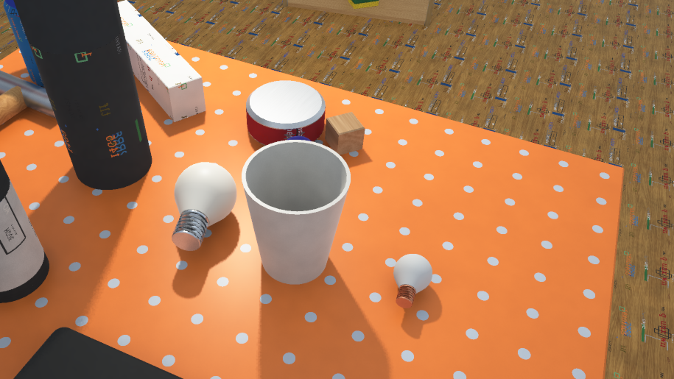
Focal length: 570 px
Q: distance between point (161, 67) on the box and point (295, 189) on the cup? Point (161, 67) on the box and point (295, 189) on the cup are 246 millimeters apart.
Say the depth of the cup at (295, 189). The distance between the lens and the cup at (295, 189) is 487 millimeters.
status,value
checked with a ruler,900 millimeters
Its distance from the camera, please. The cup at (295, 189) sits 900 millimeters from the camera.
